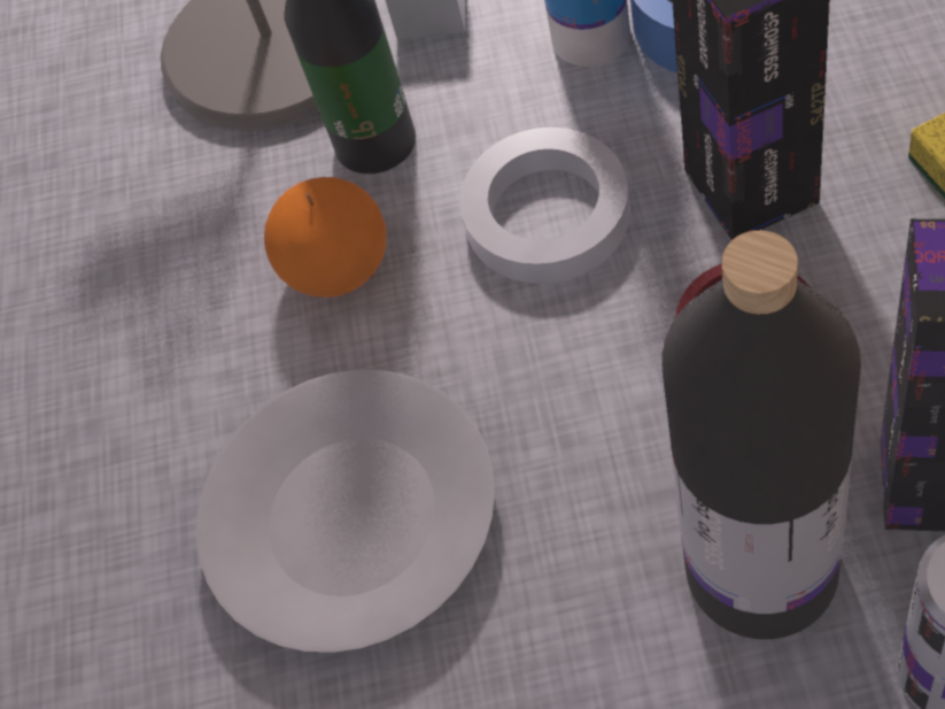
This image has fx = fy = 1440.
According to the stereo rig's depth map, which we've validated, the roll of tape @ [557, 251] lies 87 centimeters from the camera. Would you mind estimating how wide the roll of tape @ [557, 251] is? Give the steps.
Distance from the camera ≈ 87.0 cm (from the question)
Opposite edges: (464, 223), (627, 187)
Size in pixels = √((627 - 464)² + (223 - 187)²) = 167 px
Actual size = distance from the camera · size in pixels / focal length = 87.0 · 167 / 1440 = 10.1 cm
